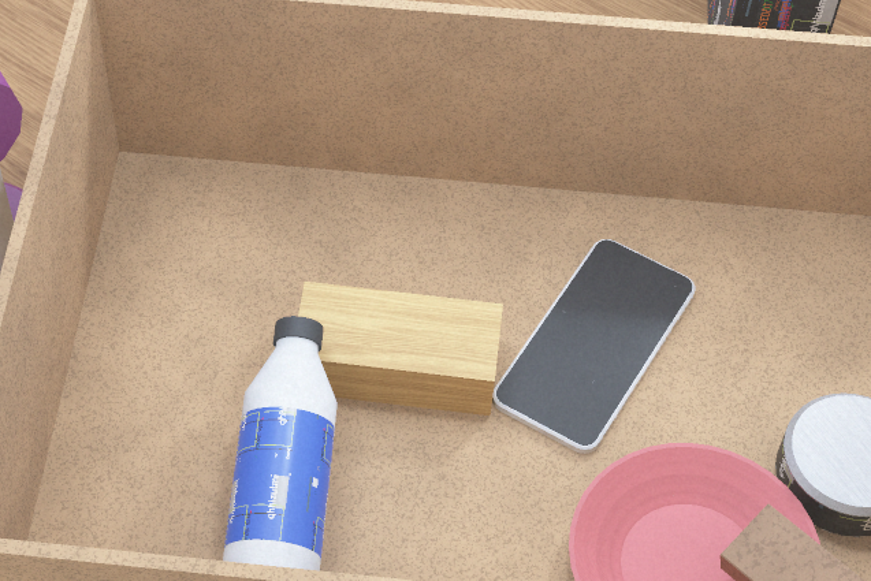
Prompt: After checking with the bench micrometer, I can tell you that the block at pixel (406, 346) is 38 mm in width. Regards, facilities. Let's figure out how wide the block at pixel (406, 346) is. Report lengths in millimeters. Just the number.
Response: 38

